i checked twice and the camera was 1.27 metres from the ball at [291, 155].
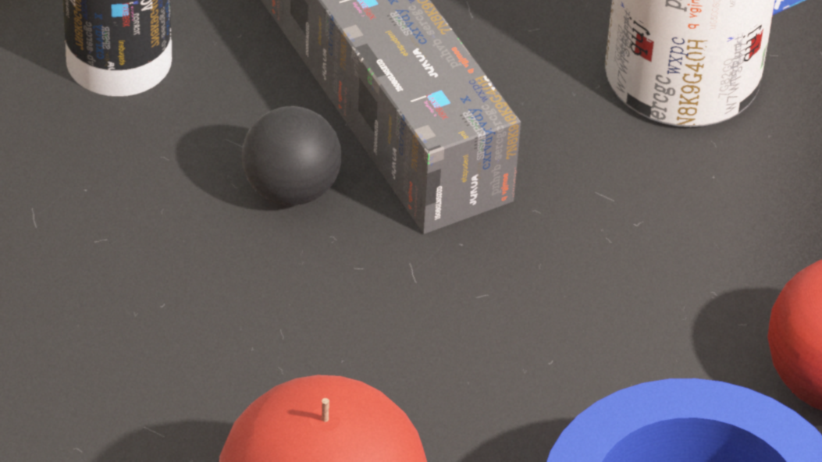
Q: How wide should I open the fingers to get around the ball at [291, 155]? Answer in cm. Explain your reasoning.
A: Depth = 127.0 cm (given)
Edges: (242, 156), (340, 156)
Size in pixels = 340 - 242 = 98 px
Focal length ≈ 3210 px
True size = depth · size in pixels / focal length = 127.0 · 98 / 3210 = 3.9 cm
